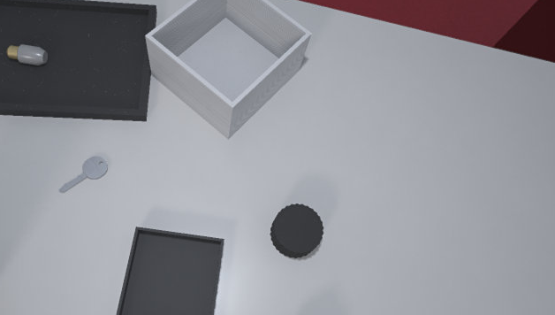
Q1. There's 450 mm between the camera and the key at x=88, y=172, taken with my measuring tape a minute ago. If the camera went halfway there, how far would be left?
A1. 225 mm

